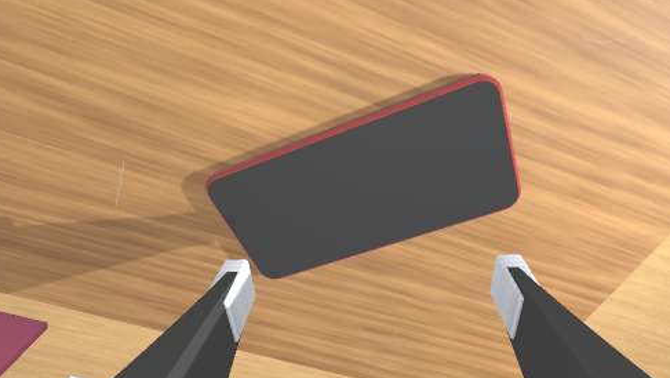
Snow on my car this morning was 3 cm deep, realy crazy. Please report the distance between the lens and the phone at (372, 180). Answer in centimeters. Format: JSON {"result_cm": 16.1}
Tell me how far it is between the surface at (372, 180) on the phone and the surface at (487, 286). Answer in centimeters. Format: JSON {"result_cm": 10.7}
